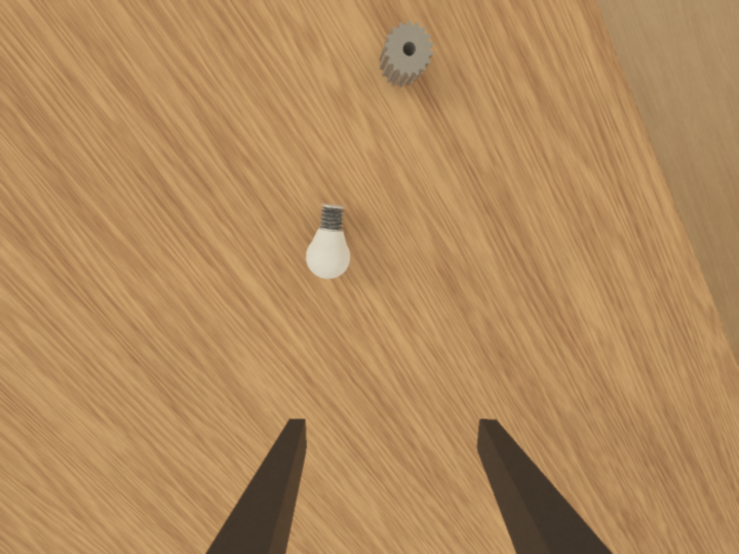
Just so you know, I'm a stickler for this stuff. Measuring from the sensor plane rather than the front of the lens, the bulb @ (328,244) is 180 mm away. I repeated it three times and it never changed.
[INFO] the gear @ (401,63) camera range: 162 mm.
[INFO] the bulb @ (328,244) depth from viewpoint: 180 mm.
